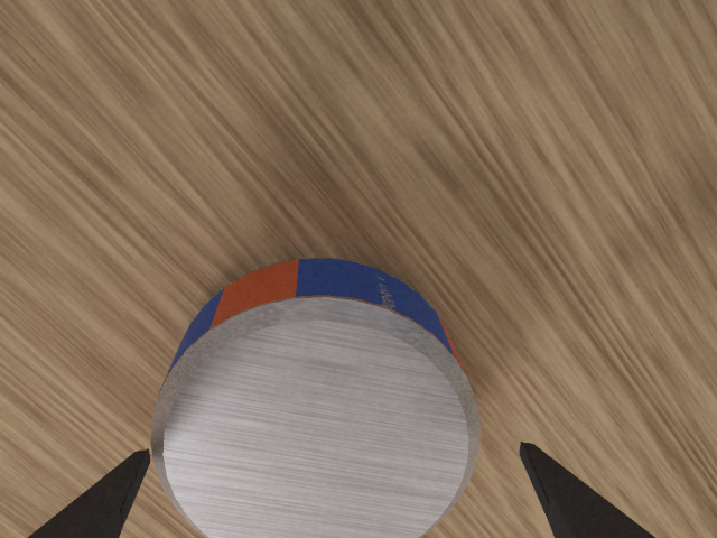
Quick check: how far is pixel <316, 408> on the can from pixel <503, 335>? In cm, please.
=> 6.6 centimetres
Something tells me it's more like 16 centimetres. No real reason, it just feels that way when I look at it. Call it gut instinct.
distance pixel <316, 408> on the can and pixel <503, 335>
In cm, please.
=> 6.6 centimetres
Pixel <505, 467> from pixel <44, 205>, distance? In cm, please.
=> 16.1 centimetres
